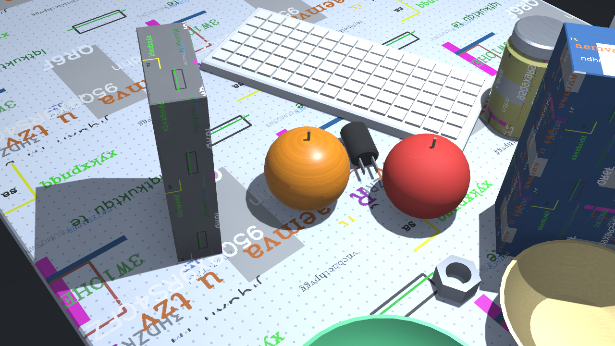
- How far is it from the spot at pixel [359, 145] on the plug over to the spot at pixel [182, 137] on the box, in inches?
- 8.5 inches.
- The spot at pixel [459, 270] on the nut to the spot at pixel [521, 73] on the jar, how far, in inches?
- 8 inches.
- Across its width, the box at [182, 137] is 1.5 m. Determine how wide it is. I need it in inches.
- About 1.5 inches, going by the photo. Is 1.5 m a typo?
